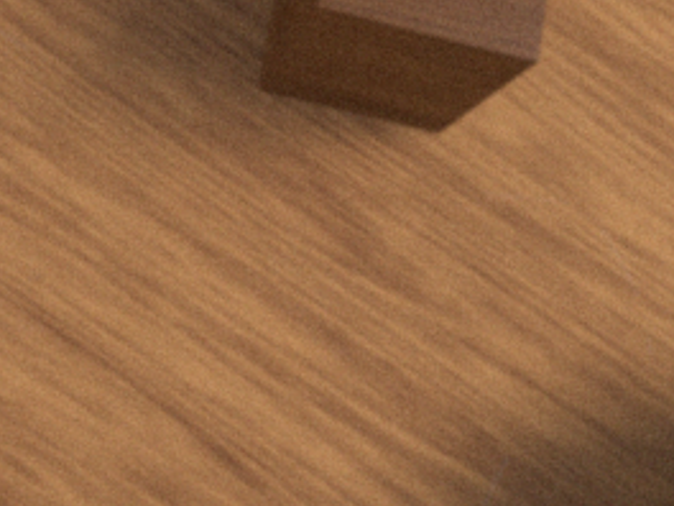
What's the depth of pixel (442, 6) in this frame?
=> approx. 25.7 cm
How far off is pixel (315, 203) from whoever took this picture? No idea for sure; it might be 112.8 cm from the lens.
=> approx. 29.8 cm
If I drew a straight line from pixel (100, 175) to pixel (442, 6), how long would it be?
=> approx. 10 cm
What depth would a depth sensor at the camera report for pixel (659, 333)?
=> approx. 32.7 cm
